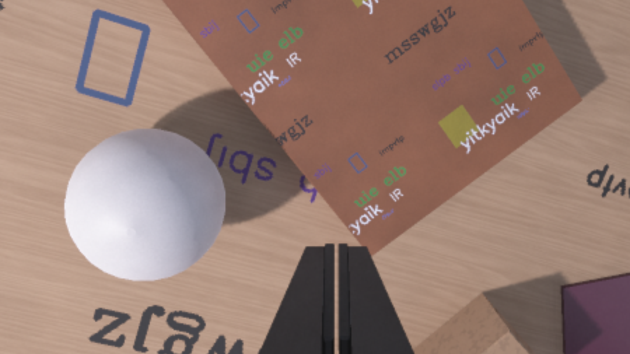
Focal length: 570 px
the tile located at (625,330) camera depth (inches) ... 14
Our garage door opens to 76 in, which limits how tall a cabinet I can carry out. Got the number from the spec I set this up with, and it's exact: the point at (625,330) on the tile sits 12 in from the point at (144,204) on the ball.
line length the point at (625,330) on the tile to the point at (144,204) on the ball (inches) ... 12
